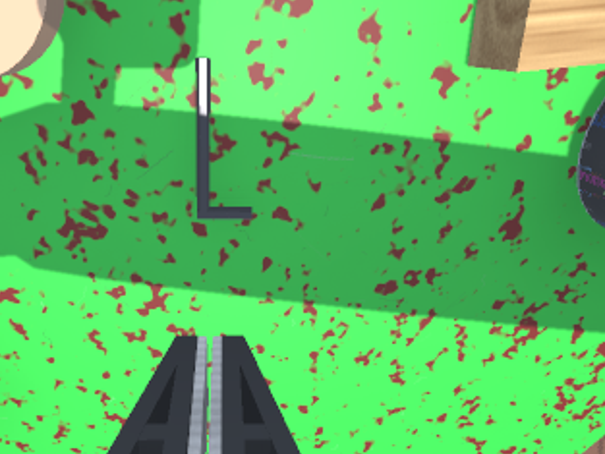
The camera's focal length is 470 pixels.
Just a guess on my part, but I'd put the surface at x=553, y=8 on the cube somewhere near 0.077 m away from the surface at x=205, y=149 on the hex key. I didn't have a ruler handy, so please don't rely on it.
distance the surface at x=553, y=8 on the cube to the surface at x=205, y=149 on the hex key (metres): 0.101
